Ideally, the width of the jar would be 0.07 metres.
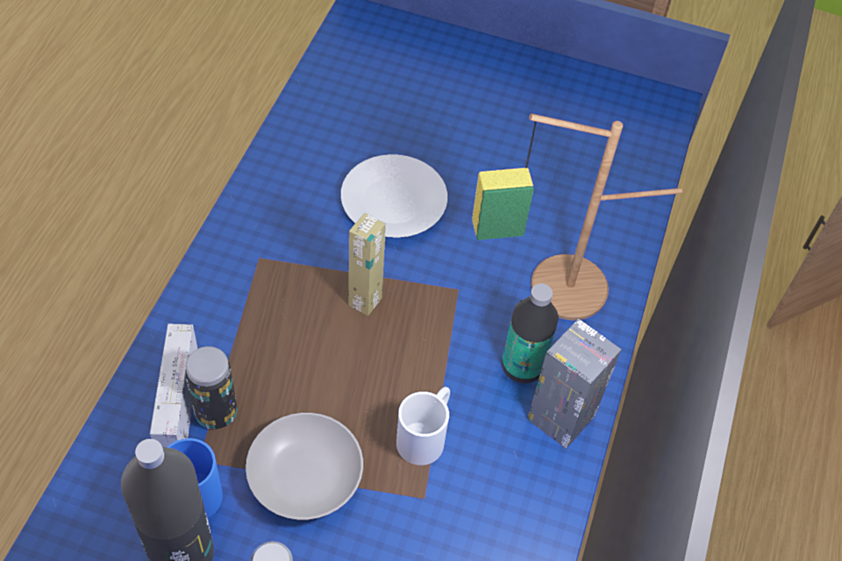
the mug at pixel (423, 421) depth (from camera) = 1.63 metres
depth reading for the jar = 1.51 metres
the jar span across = 0.06 metres
